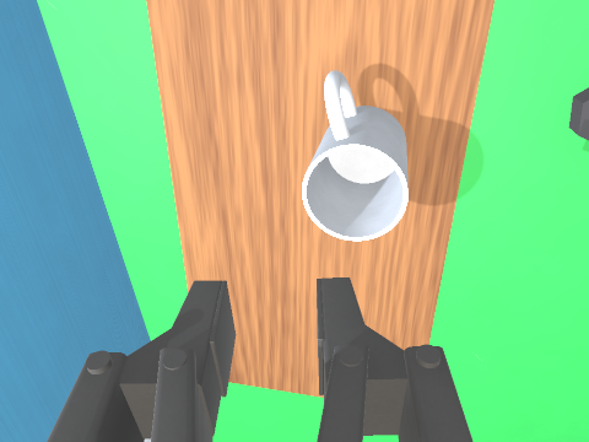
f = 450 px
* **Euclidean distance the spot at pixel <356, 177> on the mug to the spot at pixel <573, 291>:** 21 cm
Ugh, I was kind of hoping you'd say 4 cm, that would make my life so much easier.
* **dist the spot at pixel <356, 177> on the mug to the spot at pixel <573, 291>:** 21 cm
